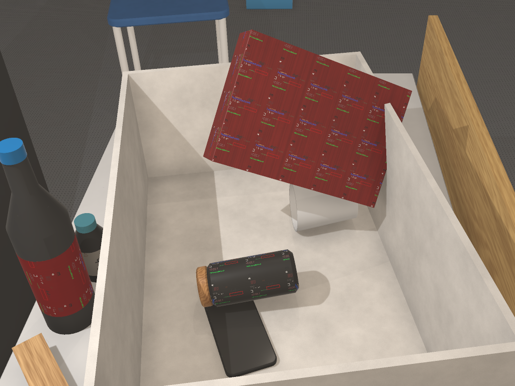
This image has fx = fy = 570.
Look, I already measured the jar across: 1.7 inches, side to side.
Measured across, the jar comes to 1.7 inches.
